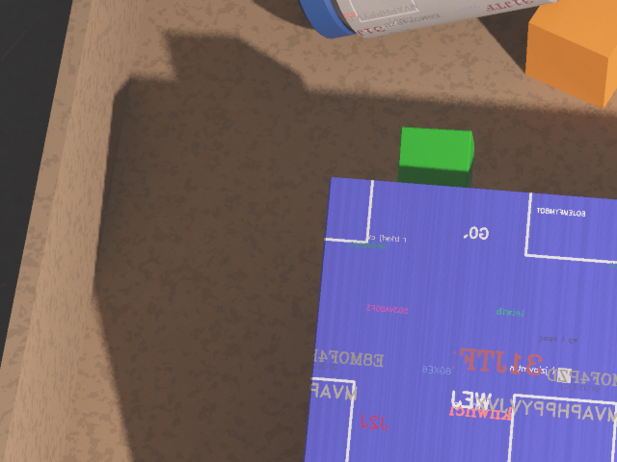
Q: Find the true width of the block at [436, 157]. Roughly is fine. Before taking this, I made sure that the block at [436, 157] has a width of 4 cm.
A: 4 cm
